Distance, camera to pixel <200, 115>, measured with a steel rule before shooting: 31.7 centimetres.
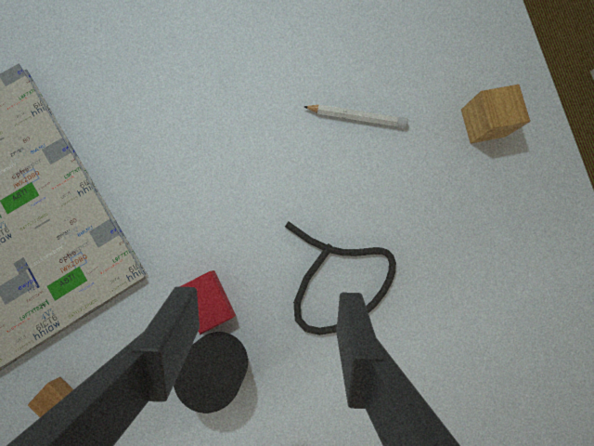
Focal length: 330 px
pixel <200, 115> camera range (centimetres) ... 31.7
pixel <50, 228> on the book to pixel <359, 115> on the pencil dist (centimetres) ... 29.4
